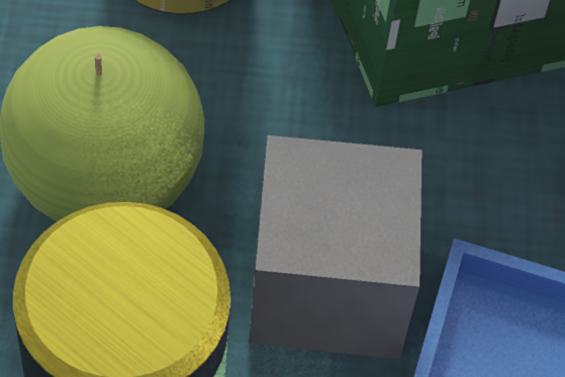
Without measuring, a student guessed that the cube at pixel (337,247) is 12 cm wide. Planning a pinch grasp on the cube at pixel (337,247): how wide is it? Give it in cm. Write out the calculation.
Depth ≈ 55.0 cm
Edge pixels: (258, 240), (419, 255)
Size in the image = √((419 - 258)² + (255 - 240)²) = 162 px
Focal length ≈ 1550 px
Physical size = depth · size in the image / focal length = 55.0 · 162 / 1550 = 5.7 cm
